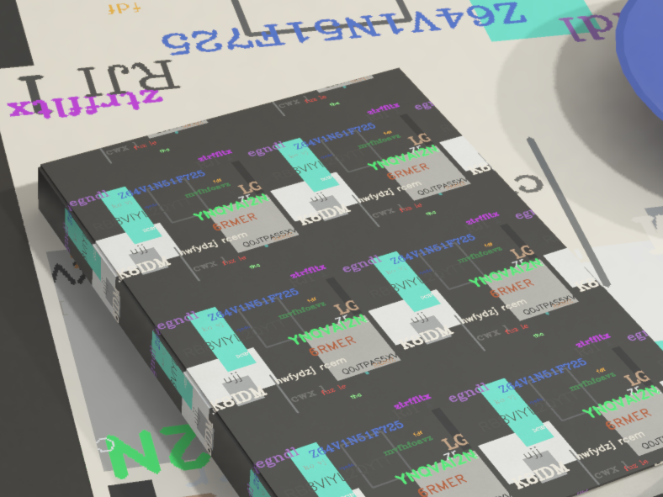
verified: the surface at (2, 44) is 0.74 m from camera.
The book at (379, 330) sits 0.625 m from the camera.
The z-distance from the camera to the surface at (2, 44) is 0.74 m.
